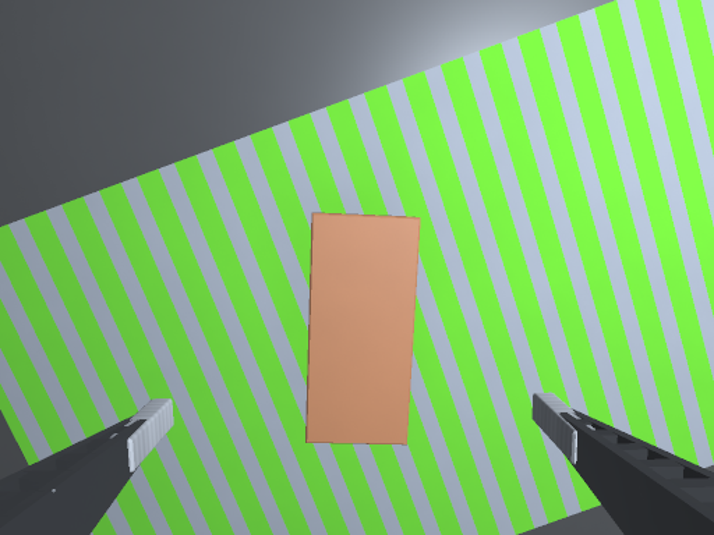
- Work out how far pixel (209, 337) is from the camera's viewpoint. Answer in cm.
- 28.3 cm
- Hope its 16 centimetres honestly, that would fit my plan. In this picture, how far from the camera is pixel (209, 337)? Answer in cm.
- 28.3 cm
